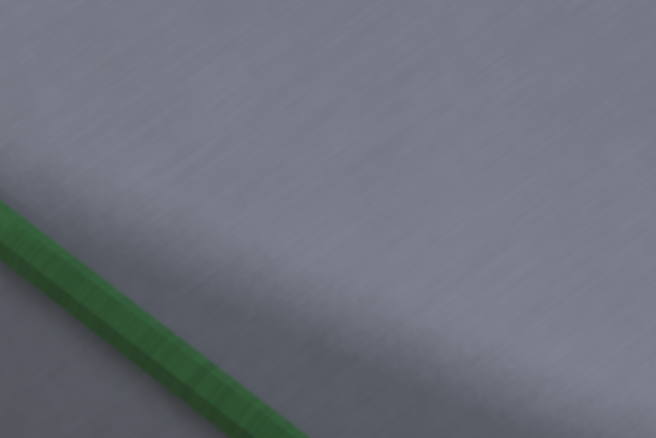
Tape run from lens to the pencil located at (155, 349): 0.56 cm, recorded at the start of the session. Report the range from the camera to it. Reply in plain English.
It looks closer to 0.561 m, so I'd double-check that 0.56 cm.
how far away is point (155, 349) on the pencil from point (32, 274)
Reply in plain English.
About 0.03 m apart.
